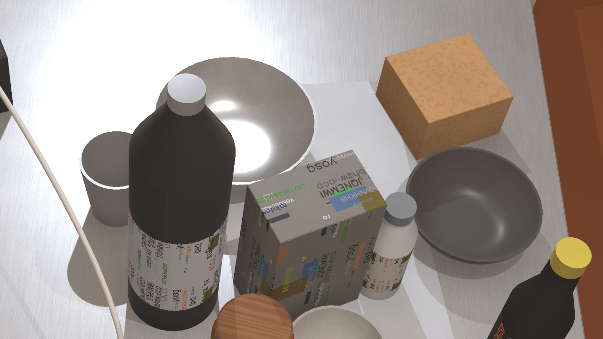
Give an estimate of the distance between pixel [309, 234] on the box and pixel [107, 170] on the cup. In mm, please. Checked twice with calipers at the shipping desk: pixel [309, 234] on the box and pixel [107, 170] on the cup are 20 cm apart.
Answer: 200
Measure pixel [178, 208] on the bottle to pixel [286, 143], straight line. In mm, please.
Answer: 230
